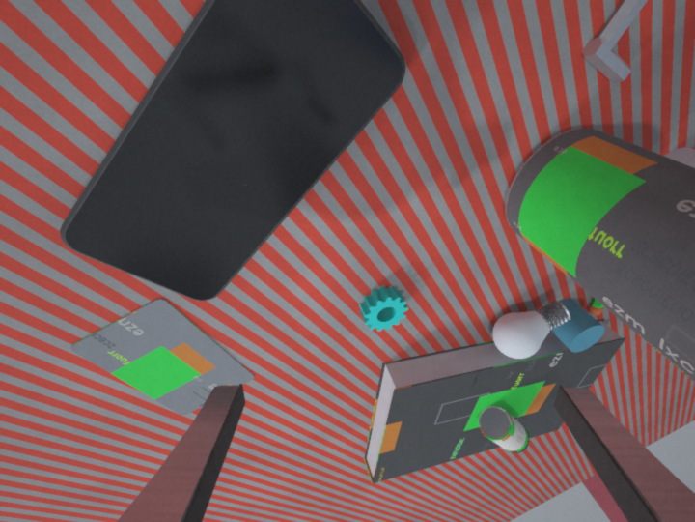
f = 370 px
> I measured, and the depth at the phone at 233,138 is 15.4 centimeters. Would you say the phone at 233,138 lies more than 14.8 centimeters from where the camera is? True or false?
true
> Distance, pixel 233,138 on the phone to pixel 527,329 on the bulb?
approx. 24.2 centimeters
